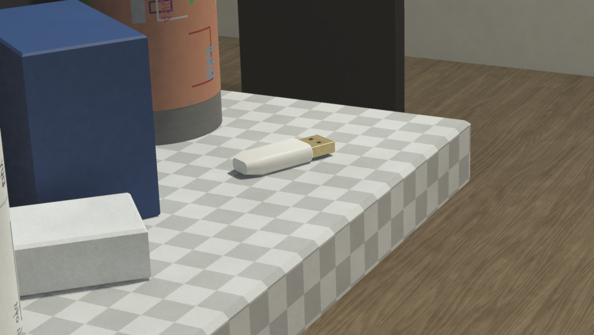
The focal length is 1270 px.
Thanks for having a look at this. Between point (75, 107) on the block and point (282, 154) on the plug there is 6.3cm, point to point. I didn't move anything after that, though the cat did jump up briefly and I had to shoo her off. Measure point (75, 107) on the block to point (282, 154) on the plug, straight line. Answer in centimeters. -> Straight line: 6.3cm.
